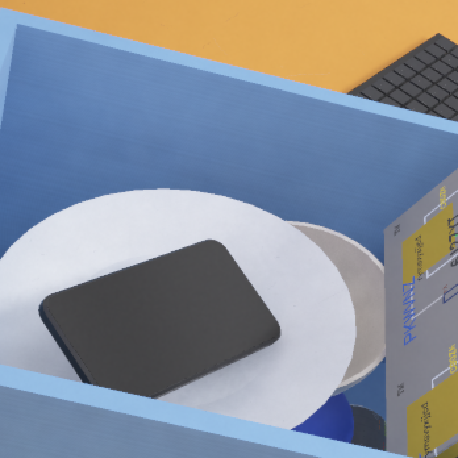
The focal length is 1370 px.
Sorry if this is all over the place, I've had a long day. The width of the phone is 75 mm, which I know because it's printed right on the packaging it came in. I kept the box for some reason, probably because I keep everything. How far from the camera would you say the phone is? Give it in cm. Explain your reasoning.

True size ≈ 7.5 cm (from the question)
Opposite edges: (133, 265), (189, 383)
Size in pixels = √((189 − 133)² + (383 − 265)²) = 131 px
Depth = focal length × true size / size in pixels = 1370 × 7.5 / 131 = 78.4 cm
